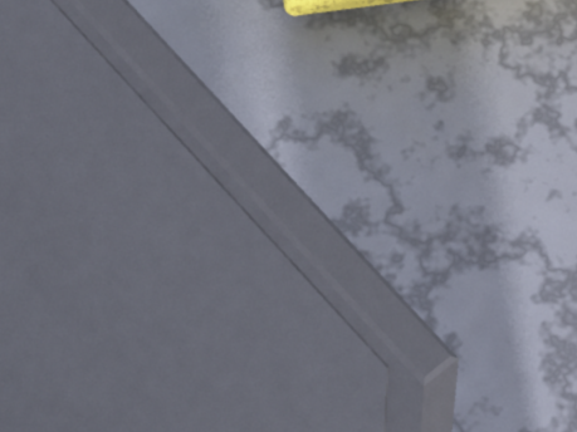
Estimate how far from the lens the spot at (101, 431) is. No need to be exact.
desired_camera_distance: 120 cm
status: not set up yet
Its depth is about 99 cm.
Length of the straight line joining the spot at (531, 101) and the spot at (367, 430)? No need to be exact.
About 50 cm apart.
